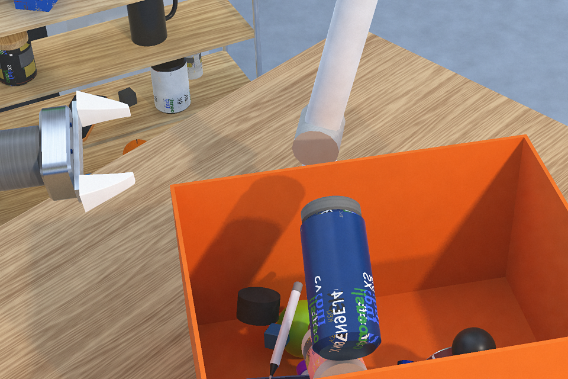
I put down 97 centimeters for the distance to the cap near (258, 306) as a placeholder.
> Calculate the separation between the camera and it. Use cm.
The depth is 121.8 cm.
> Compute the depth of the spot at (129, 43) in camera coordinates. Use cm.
217.5 cm, roughly.
